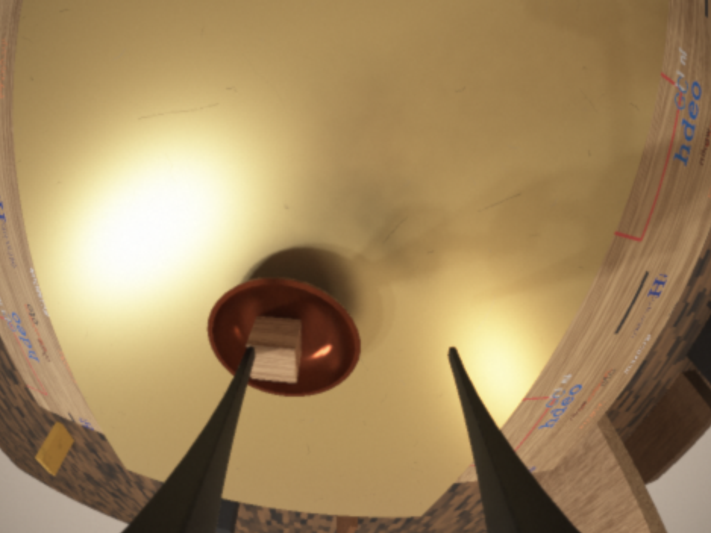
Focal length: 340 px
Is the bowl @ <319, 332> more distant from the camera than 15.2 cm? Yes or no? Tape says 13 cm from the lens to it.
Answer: No.
